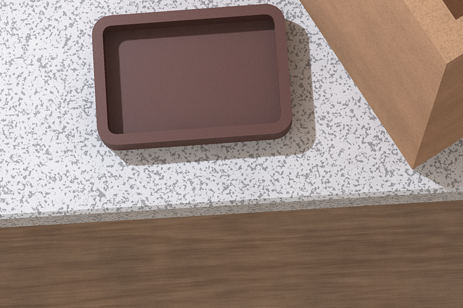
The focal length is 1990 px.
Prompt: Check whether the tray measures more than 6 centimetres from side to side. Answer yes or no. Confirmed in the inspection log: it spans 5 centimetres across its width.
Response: No.

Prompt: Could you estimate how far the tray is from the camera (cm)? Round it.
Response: About 73 centimetres.

